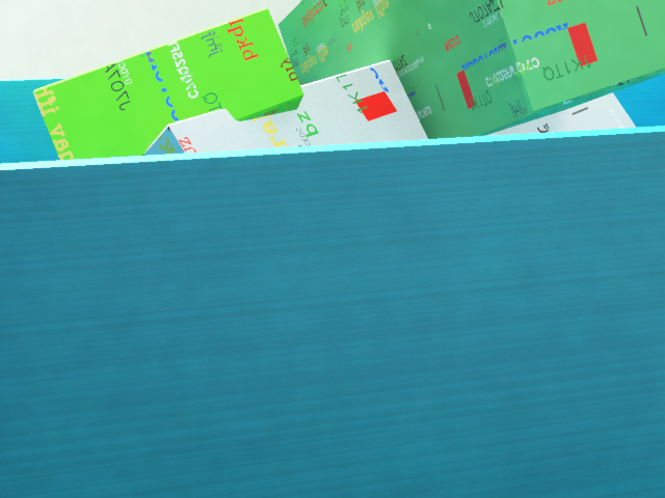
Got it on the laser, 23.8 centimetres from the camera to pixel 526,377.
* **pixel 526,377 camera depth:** 23.8 centimetres.
